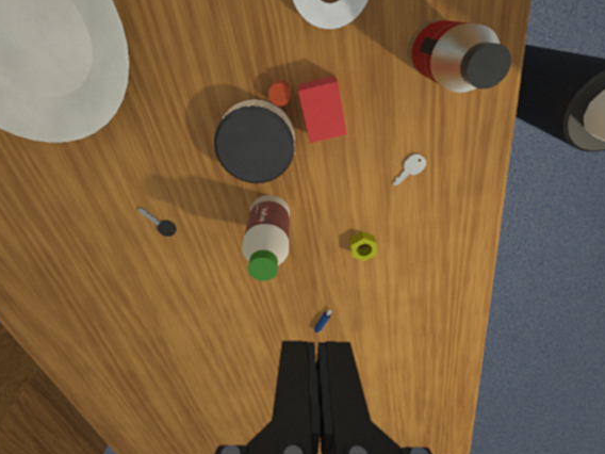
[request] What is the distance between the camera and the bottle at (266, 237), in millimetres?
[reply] 367 millimetres
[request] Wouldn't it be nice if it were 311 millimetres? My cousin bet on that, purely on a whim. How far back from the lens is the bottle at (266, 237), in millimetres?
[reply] 367 millimetres
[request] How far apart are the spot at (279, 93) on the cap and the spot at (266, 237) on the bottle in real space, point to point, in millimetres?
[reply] 147 millimetres
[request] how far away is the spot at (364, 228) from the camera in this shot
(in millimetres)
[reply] 465 millimetres
